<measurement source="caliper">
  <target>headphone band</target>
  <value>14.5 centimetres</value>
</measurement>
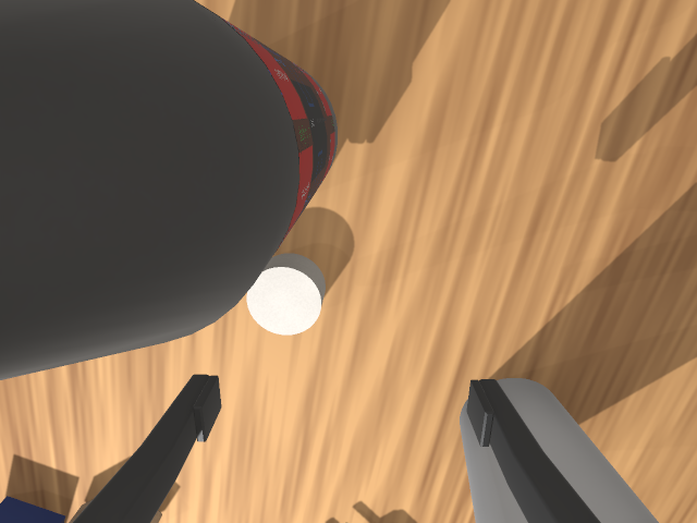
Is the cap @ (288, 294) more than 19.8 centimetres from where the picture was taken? no
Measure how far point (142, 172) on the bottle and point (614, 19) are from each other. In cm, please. I get 16.2 centimetres.
